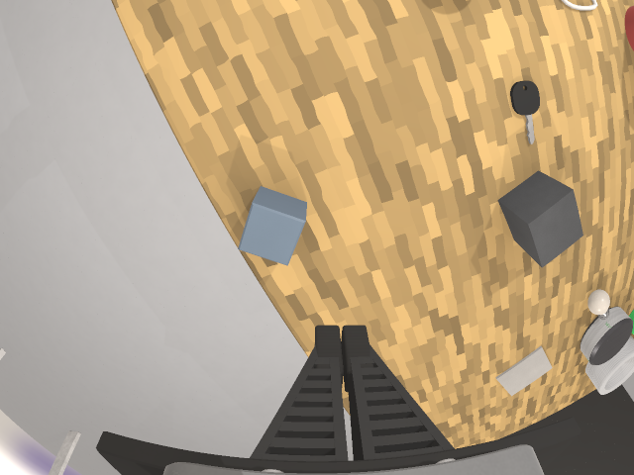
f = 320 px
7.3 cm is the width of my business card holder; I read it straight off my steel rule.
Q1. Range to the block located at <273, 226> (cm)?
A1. 20.4 cm

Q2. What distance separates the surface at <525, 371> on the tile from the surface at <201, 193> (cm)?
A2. 90.2 cm

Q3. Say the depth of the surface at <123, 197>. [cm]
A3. 91.3 cm

